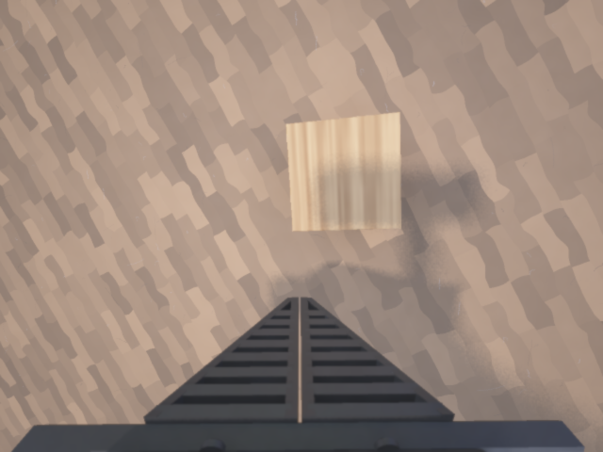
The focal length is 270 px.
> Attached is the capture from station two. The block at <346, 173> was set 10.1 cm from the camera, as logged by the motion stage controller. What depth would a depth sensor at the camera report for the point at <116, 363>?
Depth: 18.6 cm.
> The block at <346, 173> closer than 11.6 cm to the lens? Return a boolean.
True
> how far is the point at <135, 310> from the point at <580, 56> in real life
Straight line: 26.7 cm.
